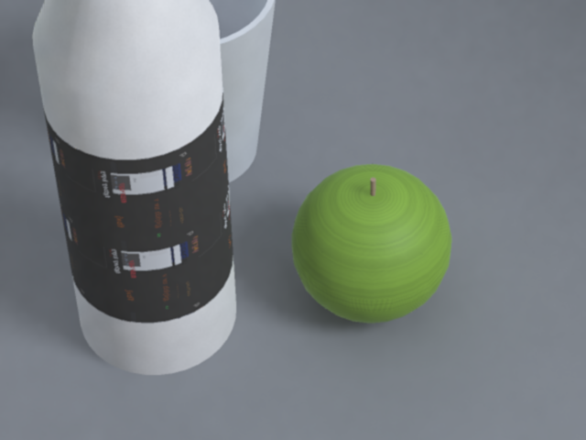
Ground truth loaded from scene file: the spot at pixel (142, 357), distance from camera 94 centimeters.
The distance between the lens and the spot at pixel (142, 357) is 94 centimeters.
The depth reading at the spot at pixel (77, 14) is 78.2 centimeters.
